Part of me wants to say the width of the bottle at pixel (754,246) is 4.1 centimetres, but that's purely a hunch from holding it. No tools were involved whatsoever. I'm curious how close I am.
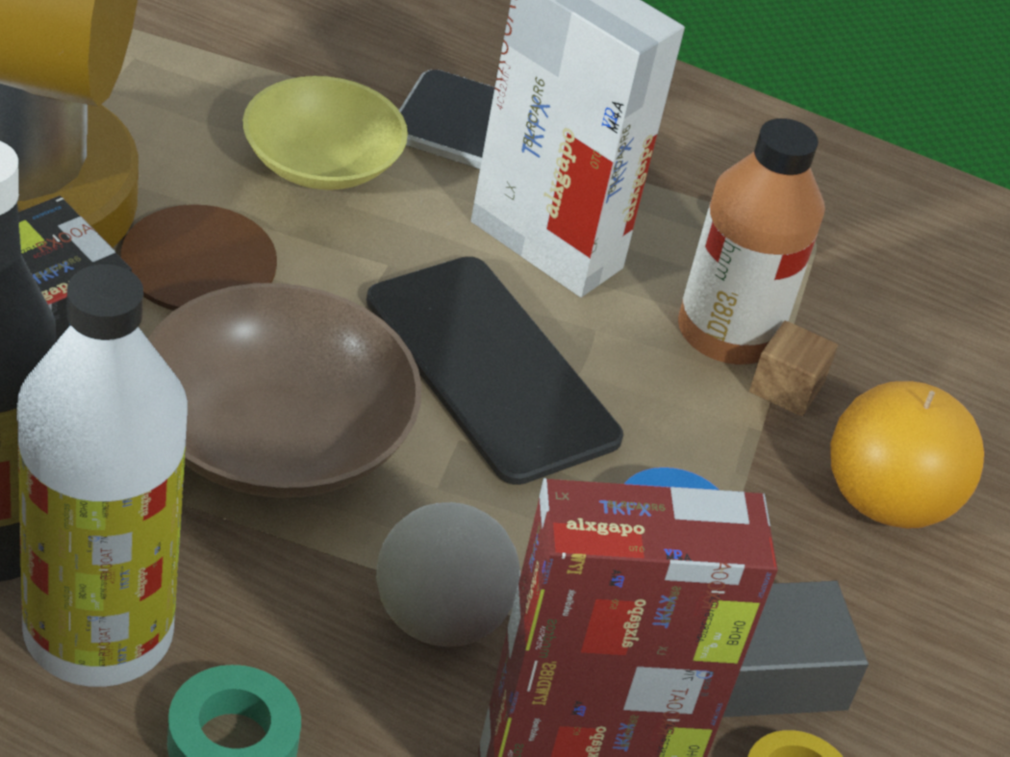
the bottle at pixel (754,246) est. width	5.7 centimetres
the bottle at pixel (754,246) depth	109.1 centimetres
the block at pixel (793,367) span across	3.5 centimetres
